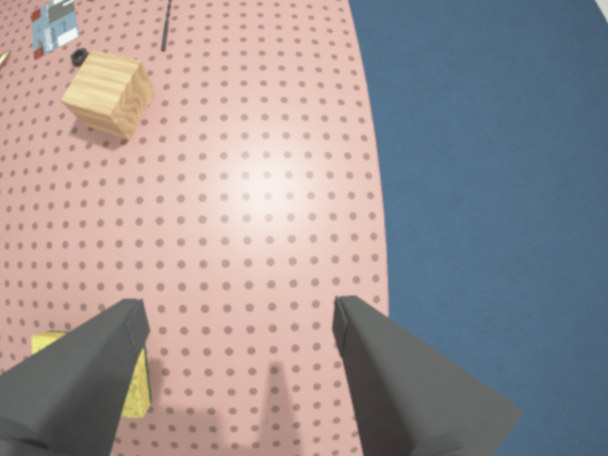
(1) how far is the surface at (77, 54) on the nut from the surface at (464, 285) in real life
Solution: Approximately 142 cm
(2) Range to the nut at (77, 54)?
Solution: Approximately 21.6 cm
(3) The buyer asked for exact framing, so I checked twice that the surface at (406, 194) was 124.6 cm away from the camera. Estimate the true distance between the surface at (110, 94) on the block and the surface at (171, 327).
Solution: Approximately 17 cm
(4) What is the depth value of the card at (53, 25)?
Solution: Approximately 21.7 cm
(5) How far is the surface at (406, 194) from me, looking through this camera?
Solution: 124.6 cm
